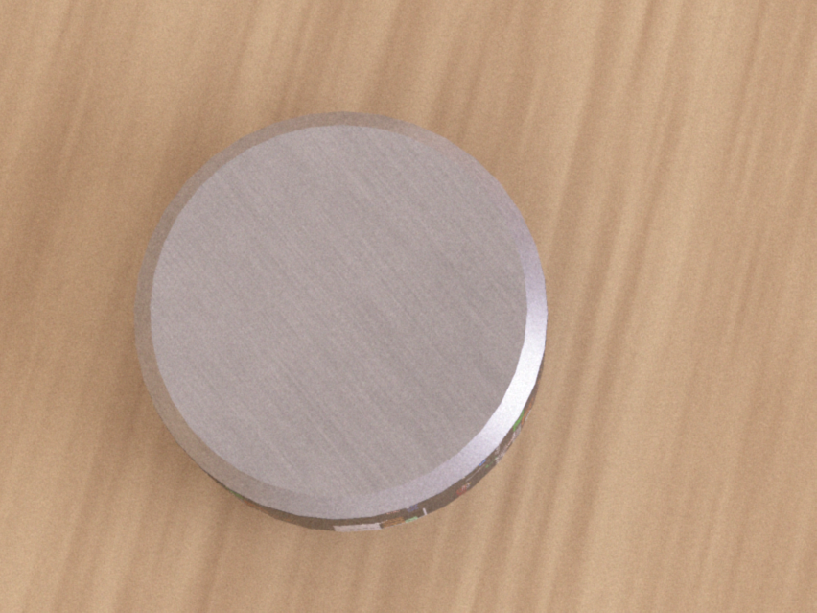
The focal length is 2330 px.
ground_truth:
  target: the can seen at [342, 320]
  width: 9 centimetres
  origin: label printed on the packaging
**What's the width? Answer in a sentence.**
The physical width of the can seen at [342, 320] comes out to 9 centimetres.

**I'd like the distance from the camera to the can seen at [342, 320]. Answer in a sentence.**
The z-distance from the camera to the can seen at [342, 320] is 49 centimetres.

